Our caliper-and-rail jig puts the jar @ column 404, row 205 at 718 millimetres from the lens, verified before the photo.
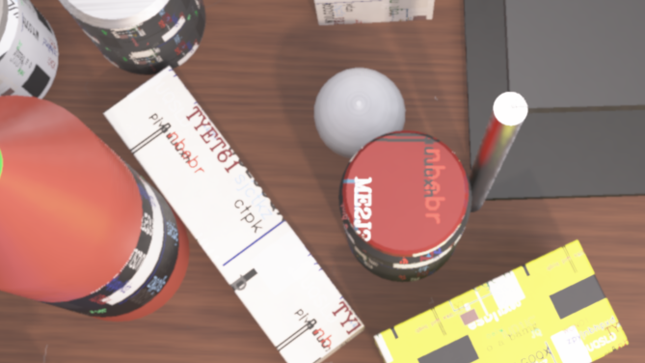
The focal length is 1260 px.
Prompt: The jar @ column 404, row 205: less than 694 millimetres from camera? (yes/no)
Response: no

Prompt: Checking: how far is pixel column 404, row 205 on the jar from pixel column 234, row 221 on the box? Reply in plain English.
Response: I get 149 millimetres.

